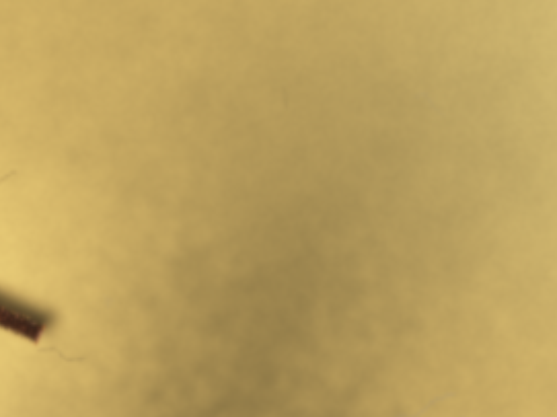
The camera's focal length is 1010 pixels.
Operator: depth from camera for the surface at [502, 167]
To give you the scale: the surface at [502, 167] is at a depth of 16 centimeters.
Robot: It's 16 centimeters, as stated.
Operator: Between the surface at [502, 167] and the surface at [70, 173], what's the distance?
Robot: 6.8 centimeters
